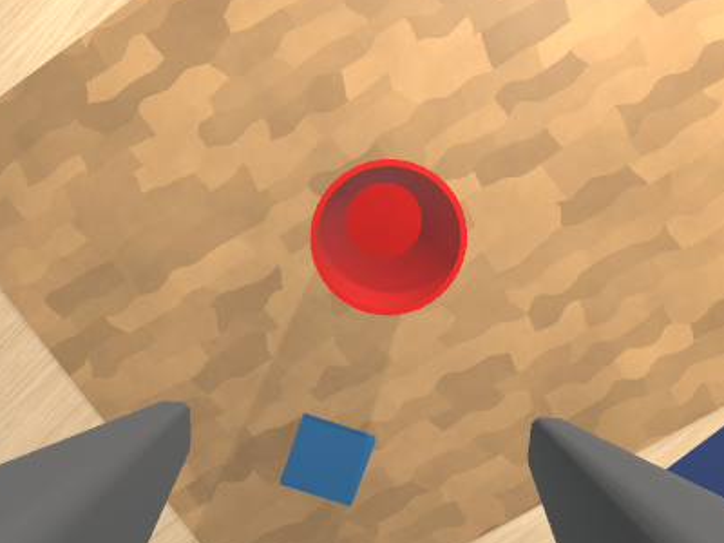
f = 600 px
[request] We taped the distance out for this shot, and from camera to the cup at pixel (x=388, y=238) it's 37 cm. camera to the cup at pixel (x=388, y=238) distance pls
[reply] That's 37 cm.
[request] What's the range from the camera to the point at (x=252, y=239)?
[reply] 37.5 cm from the camera.
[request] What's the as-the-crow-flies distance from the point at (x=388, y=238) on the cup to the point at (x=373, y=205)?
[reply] It comes to 2.2 cm.
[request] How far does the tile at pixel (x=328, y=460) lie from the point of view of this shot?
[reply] Depth: 39.4 cm.
